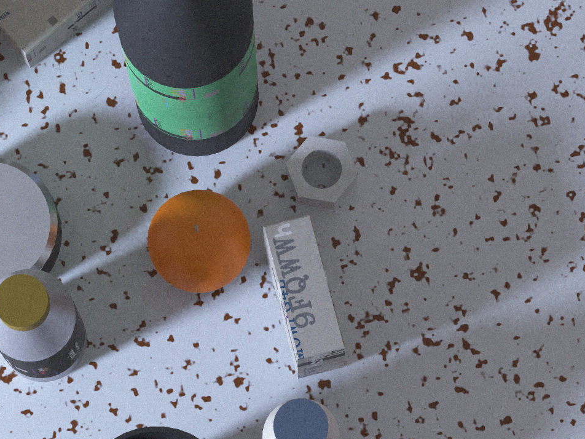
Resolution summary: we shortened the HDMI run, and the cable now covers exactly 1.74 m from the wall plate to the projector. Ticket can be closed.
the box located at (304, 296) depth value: 1.4 m.
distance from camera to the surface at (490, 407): 1.46 m.
